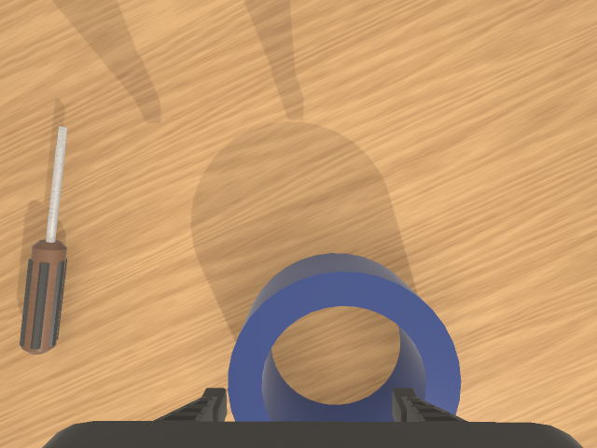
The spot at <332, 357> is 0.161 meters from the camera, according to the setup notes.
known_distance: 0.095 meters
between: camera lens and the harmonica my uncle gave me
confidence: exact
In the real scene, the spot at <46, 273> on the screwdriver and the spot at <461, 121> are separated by 0.173 meters, point to point.
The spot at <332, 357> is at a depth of 0.161 meters.
